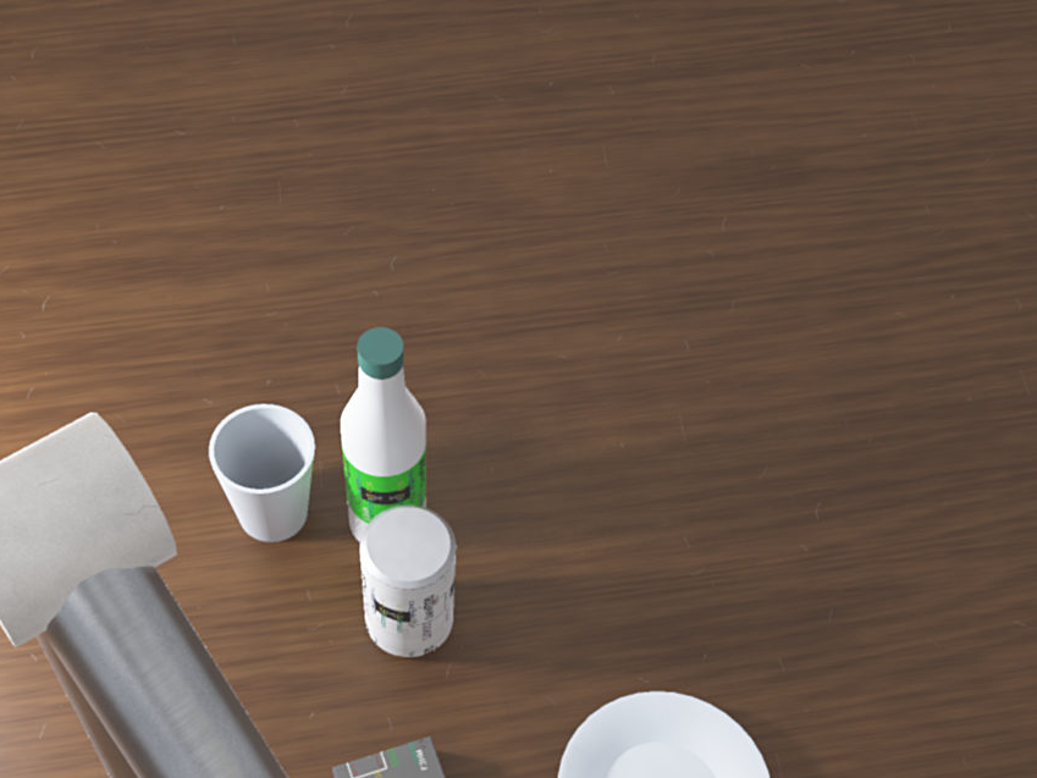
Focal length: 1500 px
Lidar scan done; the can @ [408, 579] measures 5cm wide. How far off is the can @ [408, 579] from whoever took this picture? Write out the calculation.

Physical size: about 5.0 cm (as stated)
Edges: (363, 580), (453, 580)
Size in pixels = 453 - 363 = 90 px
Depth = focal length * physical size / size in pixels = 1500 * 5.0 / 90 = 83.3 cm
